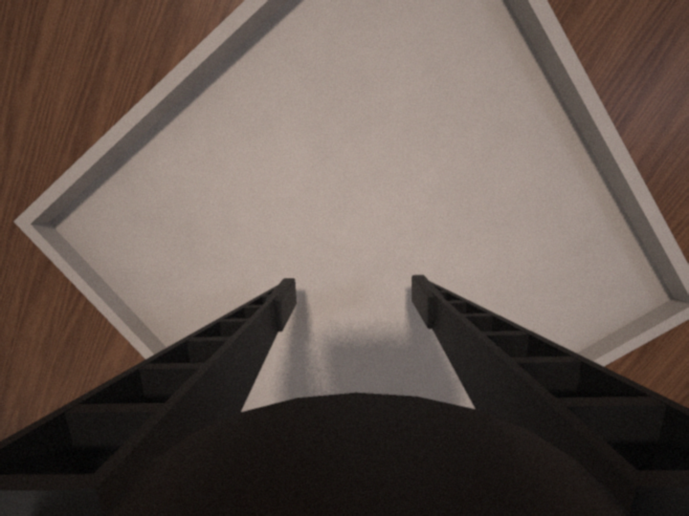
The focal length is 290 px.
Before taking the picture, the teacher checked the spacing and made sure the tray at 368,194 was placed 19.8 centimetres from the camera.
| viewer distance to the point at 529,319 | 21.3 centimetres |
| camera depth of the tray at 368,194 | 19.8 centimetres |
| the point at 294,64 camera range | 18.2 centimetres |
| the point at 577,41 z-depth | 17.8 centimetres |
